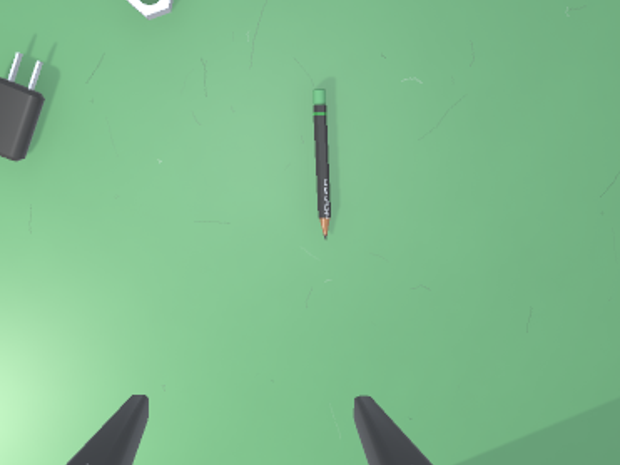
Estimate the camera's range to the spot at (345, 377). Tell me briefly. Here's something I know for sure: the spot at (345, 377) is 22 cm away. The range from the camera to the spot at (345, 377) is 22 cm.
